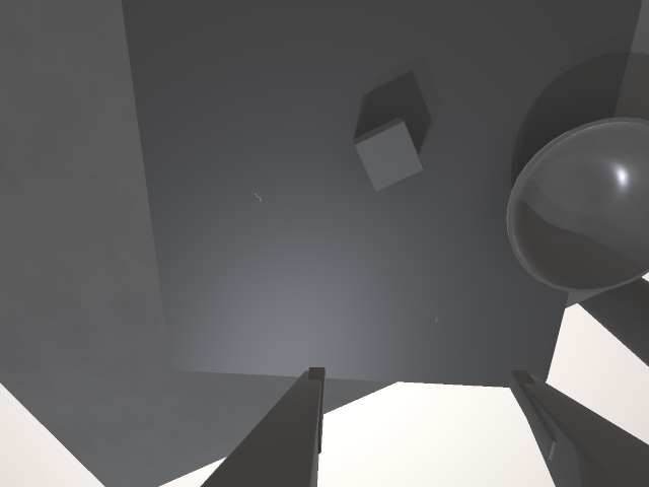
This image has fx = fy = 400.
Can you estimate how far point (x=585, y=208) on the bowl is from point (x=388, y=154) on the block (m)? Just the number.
0.183
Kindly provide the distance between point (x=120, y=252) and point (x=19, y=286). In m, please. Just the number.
0.118
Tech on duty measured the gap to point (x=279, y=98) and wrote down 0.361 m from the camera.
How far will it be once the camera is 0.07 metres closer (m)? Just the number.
0.291
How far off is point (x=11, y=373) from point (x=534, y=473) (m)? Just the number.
1.687
